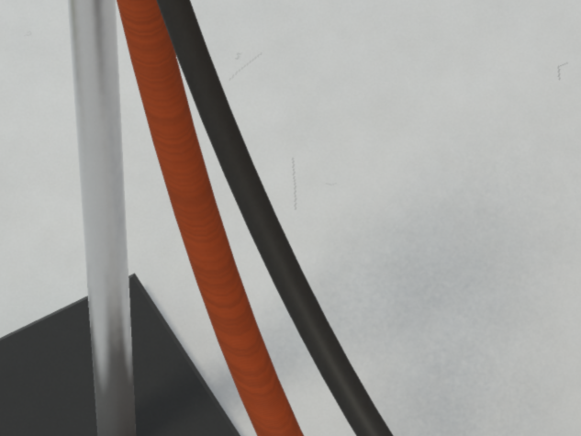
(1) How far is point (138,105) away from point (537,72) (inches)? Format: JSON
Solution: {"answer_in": 5.5}
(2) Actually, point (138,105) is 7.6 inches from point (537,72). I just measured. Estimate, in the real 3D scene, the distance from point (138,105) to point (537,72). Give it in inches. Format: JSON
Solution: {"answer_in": 7.6}
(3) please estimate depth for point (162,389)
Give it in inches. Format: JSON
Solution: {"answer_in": 51.1}
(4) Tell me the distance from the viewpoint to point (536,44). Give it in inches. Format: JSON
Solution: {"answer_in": 56.3}
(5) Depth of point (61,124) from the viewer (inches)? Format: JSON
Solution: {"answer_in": 55.1}
